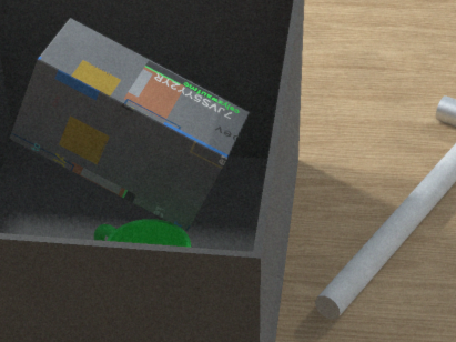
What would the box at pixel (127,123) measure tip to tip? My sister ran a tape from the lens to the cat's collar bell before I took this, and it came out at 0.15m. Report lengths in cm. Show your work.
Distance from the camera ≈ 89.6 cm
Opposite edges: (32, 74), (218, 172)
Size in the image = √((218 − 32)² + (172 − 74)²) = 210 px
Focal length ≈ 1140 px
Physical size = distance from the camera × size in the image ÷ focal length = 89.6 × 210 ÷ 1140 = 16.5 cm
